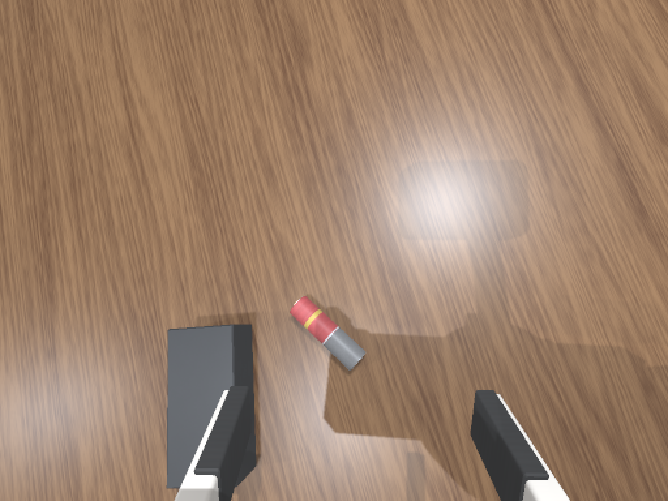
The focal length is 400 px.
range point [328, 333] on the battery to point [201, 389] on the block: 76mm
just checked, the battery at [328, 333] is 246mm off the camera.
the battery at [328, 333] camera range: 246mm
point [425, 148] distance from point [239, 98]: 146mm
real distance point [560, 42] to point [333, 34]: 161mm
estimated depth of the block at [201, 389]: 231mm
